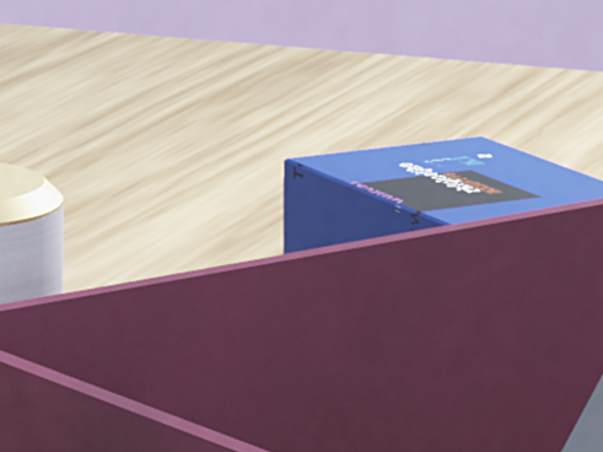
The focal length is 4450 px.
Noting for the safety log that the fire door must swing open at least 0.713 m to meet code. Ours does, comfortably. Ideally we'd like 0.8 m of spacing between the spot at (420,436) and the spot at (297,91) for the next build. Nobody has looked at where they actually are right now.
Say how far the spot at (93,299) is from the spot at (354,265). 0.071 m
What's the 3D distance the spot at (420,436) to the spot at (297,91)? 0.739 m
